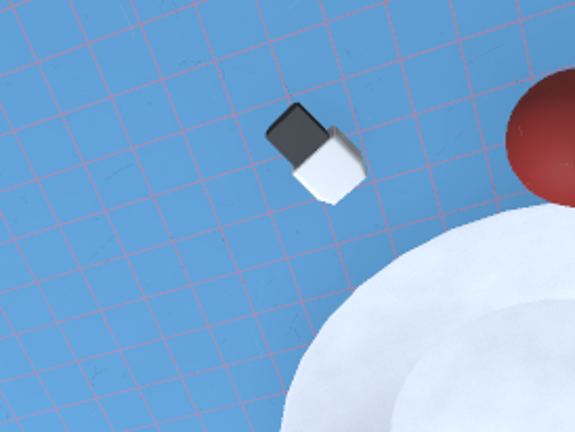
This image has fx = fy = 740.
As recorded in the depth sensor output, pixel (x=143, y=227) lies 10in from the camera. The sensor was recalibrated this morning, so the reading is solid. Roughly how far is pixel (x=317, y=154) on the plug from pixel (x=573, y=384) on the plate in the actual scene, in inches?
5in

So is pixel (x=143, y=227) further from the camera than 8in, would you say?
yes

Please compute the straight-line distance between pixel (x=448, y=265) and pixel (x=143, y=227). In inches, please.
4in

